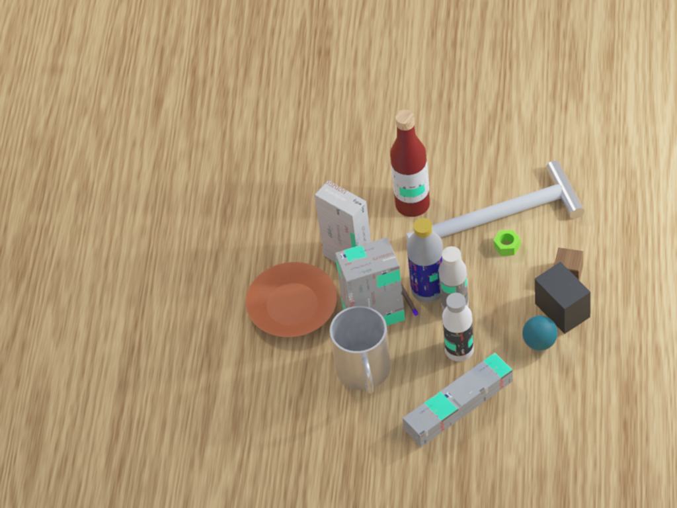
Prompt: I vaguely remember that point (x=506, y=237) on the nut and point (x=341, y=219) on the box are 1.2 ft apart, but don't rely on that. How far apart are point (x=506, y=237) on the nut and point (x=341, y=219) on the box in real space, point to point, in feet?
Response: 1 ft

